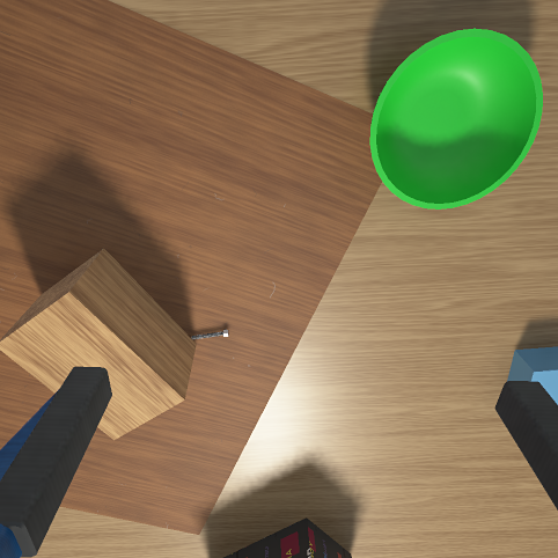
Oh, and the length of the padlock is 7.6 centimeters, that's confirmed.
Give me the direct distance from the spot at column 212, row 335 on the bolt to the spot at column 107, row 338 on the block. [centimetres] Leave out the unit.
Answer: 7.8
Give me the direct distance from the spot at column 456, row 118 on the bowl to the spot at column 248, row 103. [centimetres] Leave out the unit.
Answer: 10.9
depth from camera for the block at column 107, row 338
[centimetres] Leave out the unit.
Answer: 21.5
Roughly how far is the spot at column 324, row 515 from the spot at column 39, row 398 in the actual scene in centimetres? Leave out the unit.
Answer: 26.6
